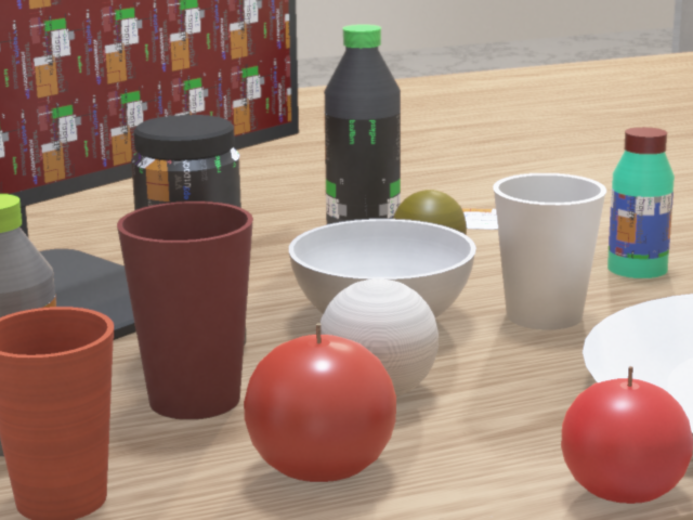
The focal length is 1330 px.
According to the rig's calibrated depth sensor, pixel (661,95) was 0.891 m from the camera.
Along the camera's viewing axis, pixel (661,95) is 0.891 m out.
